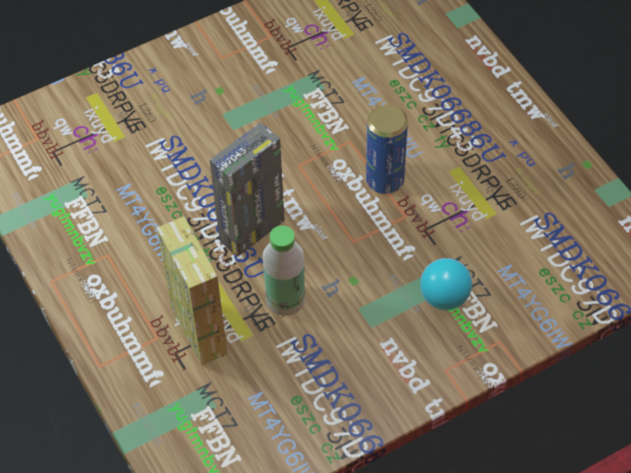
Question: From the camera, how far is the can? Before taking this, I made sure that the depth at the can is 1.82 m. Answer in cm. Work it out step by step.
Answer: Distance from the camera ≈ 182.0 cm (from the question)
There's nothing to calculate: the depth is 182.0 cm.
